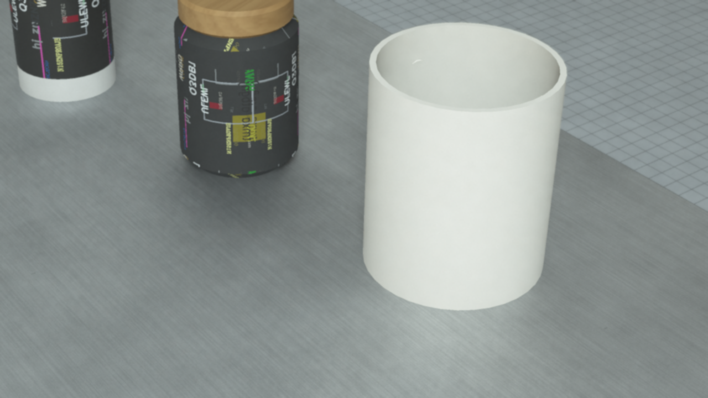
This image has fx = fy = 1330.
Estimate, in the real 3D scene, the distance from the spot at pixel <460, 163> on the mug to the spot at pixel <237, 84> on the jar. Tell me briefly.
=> 6 in
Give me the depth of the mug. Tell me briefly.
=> Roughly 23 in.
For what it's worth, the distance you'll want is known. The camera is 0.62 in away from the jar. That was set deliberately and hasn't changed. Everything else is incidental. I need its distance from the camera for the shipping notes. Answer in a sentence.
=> It looks closer to 27 in, so I'd double-check that 0.62 in.
